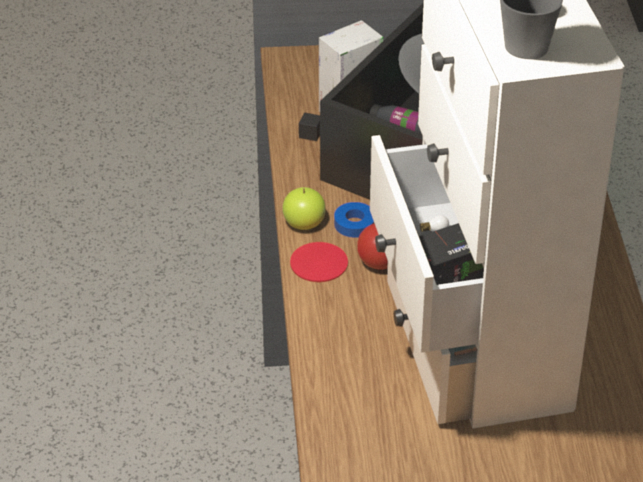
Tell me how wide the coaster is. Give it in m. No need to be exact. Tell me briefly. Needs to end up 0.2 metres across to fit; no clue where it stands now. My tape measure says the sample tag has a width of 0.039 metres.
Edge to edge, the coaster spans 0.1 metres.
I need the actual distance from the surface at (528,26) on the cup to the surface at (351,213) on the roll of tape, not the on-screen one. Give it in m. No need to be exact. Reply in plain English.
Straight-line distance, the surface at (528,26) on the cup to the surface at (351,213) on the roll of tape: 0.8 metres.
